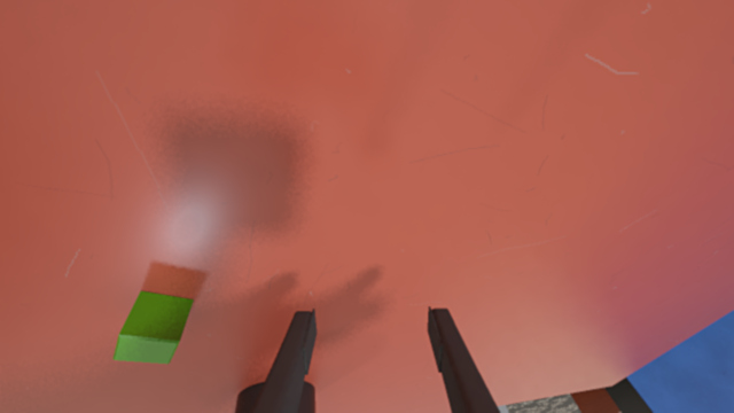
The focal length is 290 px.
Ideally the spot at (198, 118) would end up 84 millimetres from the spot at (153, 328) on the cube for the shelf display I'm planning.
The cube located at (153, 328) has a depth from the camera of 133 millimetres.
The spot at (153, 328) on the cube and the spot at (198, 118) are 102 millimetres apart.
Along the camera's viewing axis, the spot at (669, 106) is 121 millimetres out.
